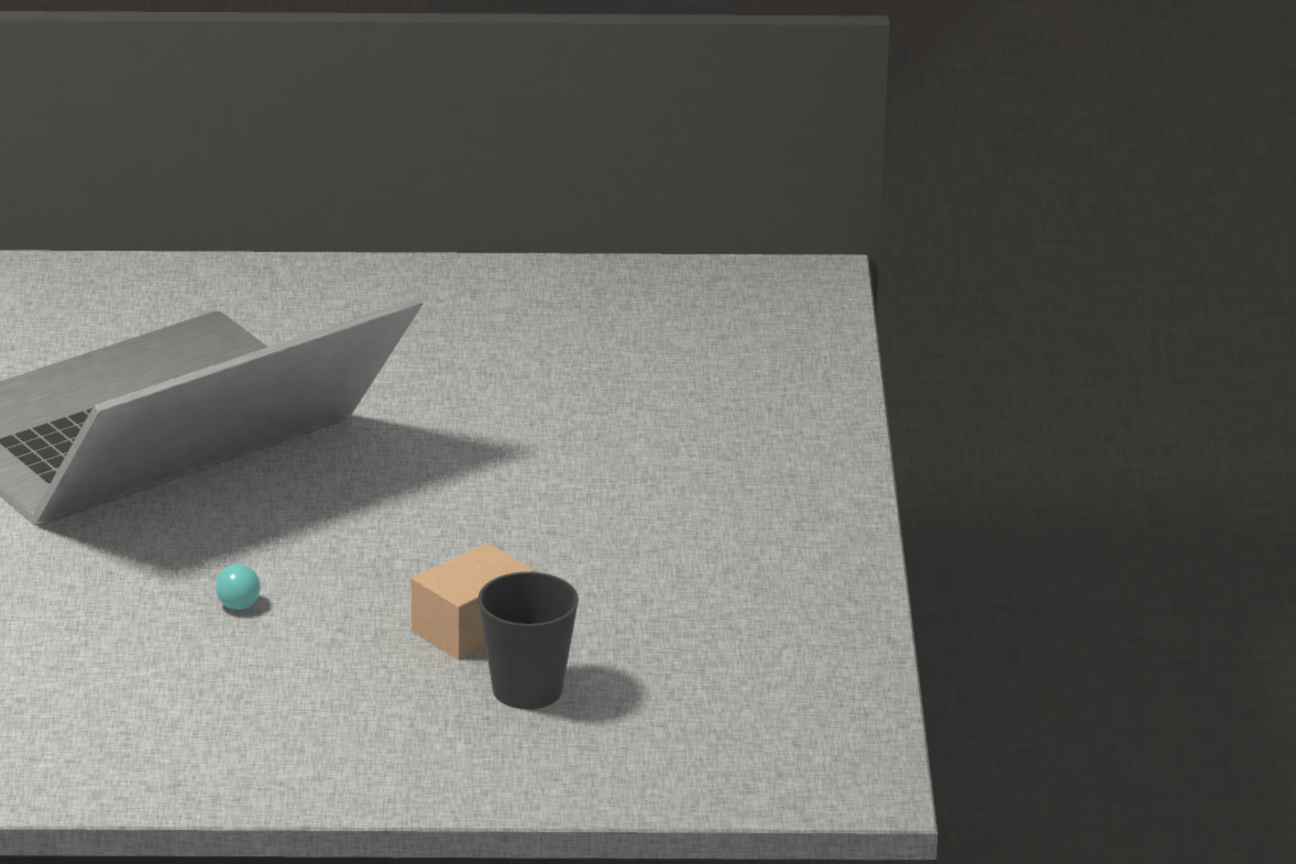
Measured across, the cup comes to 0.07 m.
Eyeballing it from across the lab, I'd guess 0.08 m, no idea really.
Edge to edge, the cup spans 0.07 m.
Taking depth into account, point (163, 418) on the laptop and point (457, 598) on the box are 0.33 m apart.
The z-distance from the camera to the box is 4.42 m.
